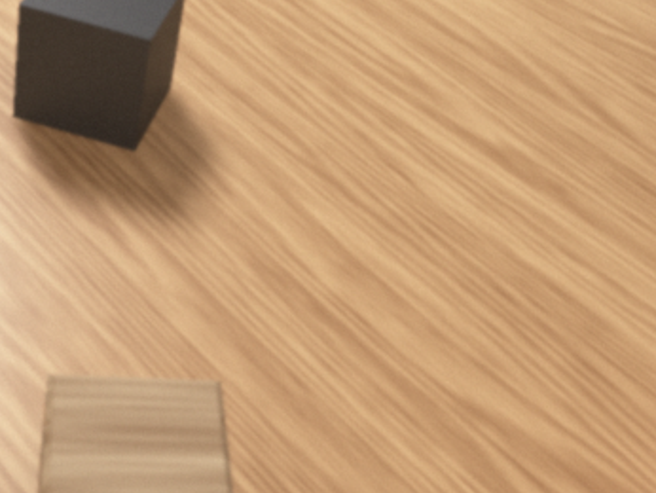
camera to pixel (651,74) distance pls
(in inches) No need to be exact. The camera is 17 inches from pixel (651,74).
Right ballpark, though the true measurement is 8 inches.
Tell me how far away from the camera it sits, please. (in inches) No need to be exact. Depth: 8 inches.
